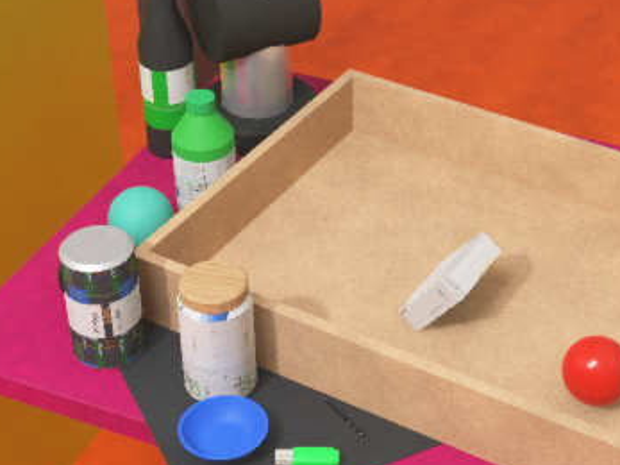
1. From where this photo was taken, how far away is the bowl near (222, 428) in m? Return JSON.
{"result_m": 1.208}
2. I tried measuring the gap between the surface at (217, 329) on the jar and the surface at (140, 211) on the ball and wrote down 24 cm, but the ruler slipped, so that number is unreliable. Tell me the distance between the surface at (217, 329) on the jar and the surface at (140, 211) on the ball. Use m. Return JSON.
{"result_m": 0.242}
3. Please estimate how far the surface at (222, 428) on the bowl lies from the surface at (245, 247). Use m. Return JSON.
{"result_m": 0.258}
